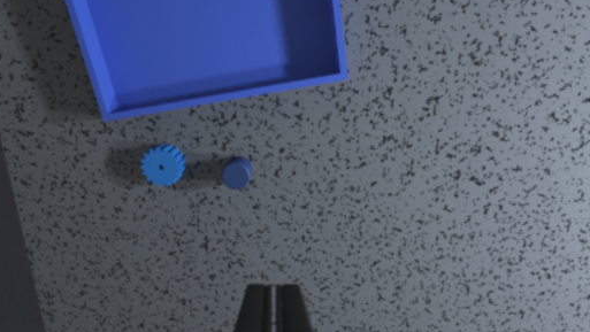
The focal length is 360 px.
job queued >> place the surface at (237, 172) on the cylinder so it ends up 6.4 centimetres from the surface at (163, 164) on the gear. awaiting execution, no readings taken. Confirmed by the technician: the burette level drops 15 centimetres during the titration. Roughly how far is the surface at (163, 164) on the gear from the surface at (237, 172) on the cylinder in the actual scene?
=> 8.3 centimetres
